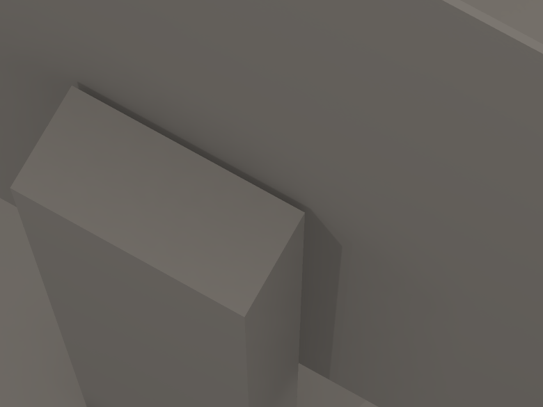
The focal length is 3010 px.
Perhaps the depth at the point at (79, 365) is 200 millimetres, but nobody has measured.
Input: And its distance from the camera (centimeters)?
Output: around 79.8 cm
